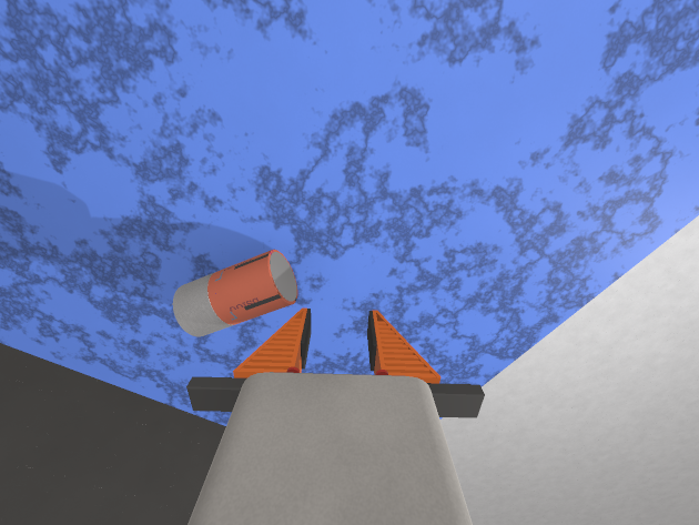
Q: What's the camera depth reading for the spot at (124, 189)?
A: Approximately 0.159 m
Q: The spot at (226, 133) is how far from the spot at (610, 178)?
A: Approximately 0.204 m
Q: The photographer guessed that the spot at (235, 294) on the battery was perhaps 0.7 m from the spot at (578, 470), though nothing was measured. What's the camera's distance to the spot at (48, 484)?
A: Approximately 0.214 m
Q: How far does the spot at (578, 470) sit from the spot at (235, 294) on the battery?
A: Approximately 2.676 m
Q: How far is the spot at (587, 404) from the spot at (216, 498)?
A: Approximately 2.153 m
